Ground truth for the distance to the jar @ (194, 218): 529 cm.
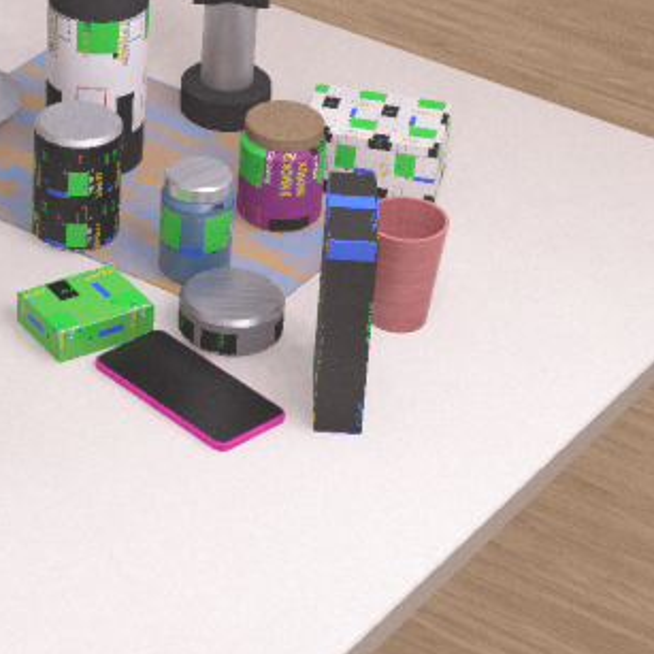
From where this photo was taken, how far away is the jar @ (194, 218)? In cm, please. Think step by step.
Distance = 529.0 cm, as given
Answer: 529.0 cm
